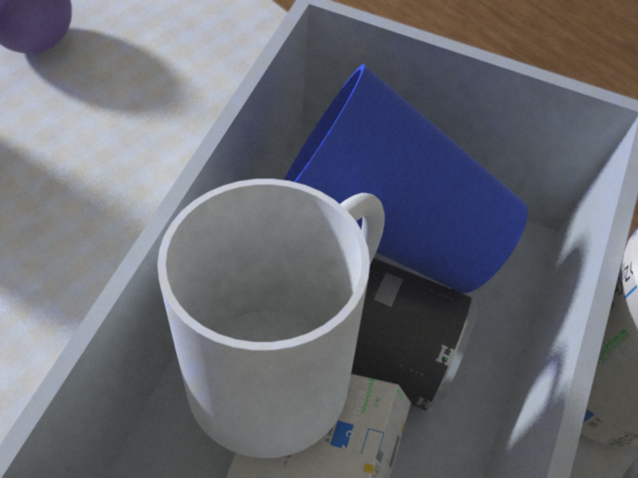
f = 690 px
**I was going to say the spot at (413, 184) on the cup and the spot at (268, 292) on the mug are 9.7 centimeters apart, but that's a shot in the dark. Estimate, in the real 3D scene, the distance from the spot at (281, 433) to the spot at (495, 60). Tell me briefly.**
Approximately 22.5 centimeters.

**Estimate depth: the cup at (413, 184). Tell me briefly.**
32.8 centimeters.

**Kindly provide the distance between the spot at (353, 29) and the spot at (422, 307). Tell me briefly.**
roughly 16.1 centimeters

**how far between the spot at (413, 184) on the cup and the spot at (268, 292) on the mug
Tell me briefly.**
approx 8.8 centimeters

